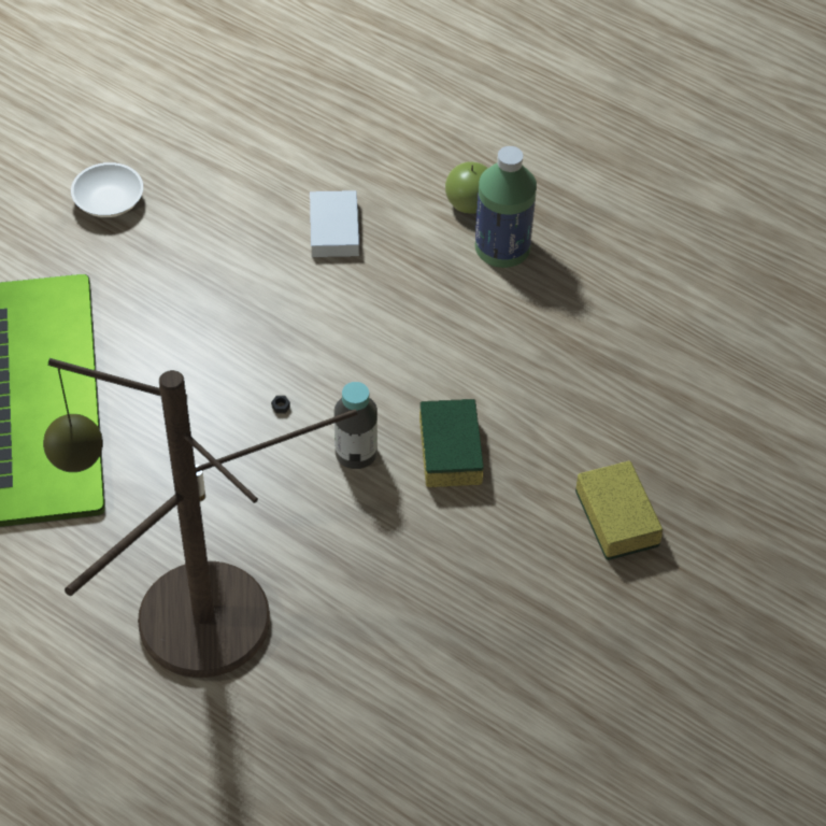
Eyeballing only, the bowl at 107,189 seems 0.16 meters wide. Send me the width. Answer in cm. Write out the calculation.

Distance ~ 236.5 cm
Endpoints: (71, 189), (142, 189)
Size in pixels = 142 - 71 = 71 px
Focal length ~ 1870 px
Real size = distance * size in pixels / focal length = 236.5 * 71 / 1870 = 9.0 cm
